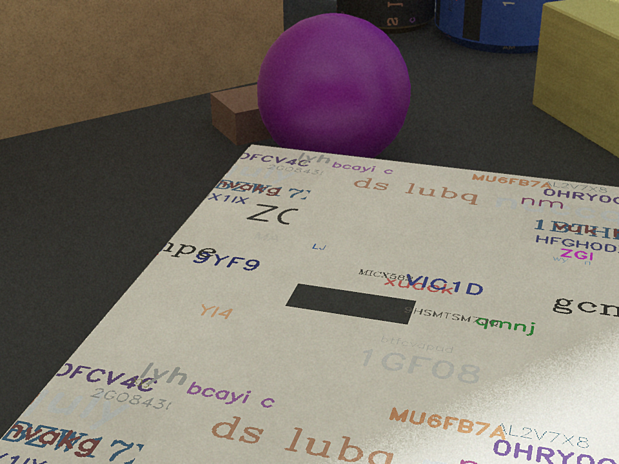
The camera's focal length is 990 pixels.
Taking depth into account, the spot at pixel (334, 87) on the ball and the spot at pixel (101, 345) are 13.7cm apart.
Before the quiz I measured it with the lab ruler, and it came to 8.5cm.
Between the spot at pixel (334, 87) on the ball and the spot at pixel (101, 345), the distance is 8.5cm.
